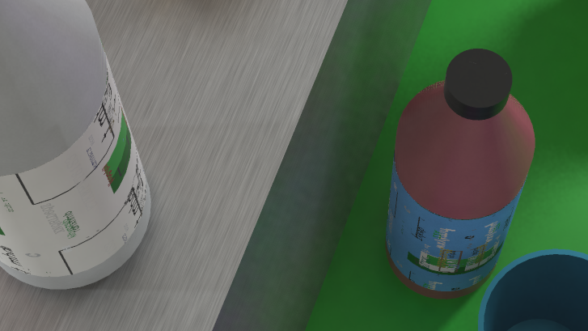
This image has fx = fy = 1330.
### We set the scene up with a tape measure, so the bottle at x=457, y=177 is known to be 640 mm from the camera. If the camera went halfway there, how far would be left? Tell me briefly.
Going by the figure you gave, it's 320 mm.

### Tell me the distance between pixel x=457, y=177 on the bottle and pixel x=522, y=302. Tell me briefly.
I get 145 mm.

